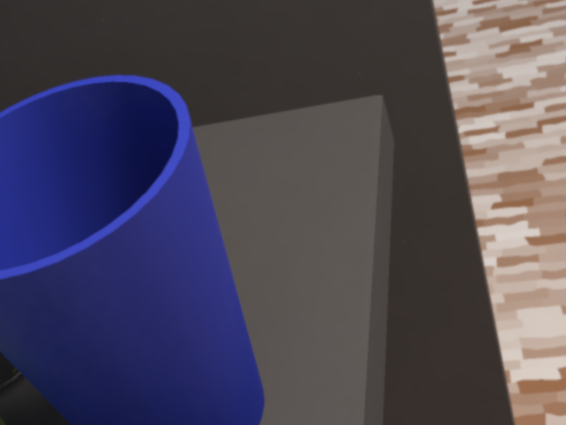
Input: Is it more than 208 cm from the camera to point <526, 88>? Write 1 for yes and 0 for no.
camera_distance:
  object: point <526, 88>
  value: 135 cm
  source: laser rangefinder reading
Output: 0
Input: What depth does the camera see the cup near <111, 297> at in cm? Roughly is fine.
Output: about 19 cm
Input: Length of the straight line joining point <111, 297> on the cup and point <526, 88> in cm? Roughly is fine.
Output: about 124 cm
